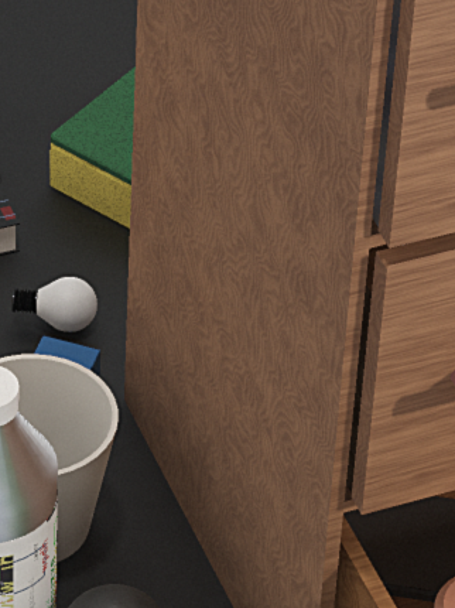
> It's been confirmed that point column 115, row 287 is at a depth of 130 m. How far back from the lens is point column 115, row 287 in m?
Roughly 1.93 m. The 130 m figure must have the wrong number or unit.
